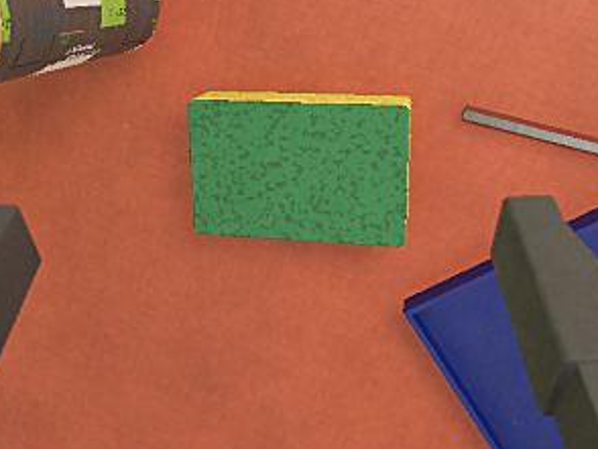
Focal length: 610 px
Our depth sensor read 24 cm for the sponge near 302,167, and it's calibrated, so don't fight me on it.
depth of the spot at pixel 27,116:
28 cm
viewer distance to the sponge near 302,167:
24 cm
